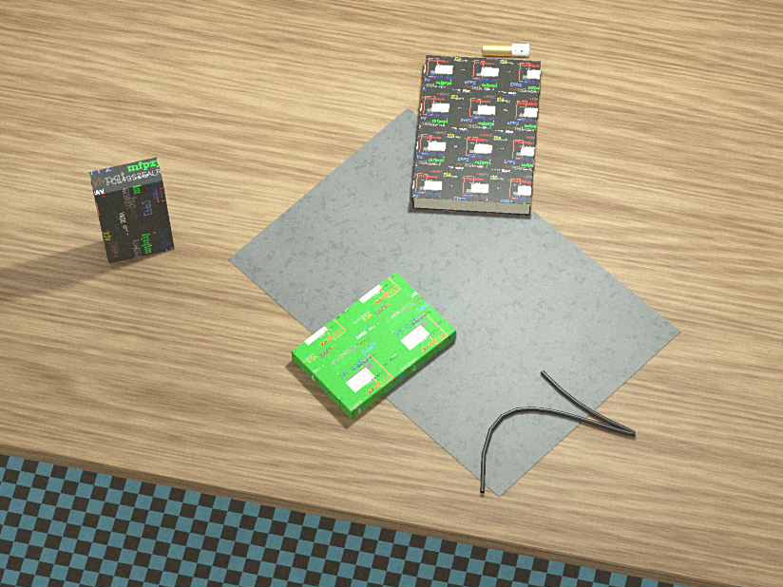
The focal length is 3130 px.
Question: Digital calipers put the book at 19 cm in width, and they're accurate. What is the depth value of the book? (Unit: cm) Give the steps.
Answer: Actual span = 19.0 cm, as given
Edge pixels: (418, 130), (535, 139)
Span in pixels = sqrt((535 - 418)**2 + (139 - 130)**2) = 117 px
Depth = focal length * actual span / span in pixels = 3130 * 19.0 / 117 = 508.3 cm
